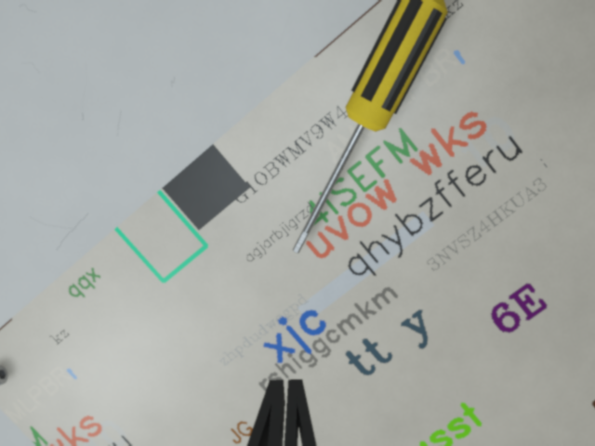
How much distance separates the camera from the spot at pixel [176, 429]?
Approximately 31 cm
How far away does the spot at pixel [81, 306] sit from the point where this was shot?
Approximately 30 cm
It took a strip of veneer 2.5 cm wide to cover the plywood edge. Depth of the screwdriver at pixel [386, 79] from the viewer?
Approximately 24 cm
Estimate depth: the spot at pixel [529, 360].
Approximately 28 cm
